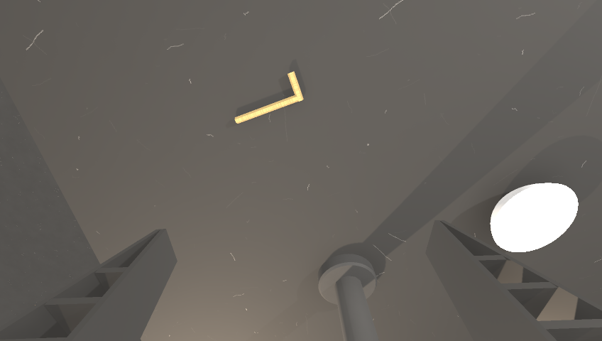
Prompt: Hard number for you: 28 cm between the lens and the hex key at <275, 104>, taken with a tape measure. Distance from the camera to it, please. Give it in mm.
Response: 280

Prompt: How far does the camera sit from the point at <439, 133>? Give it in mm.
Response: 306

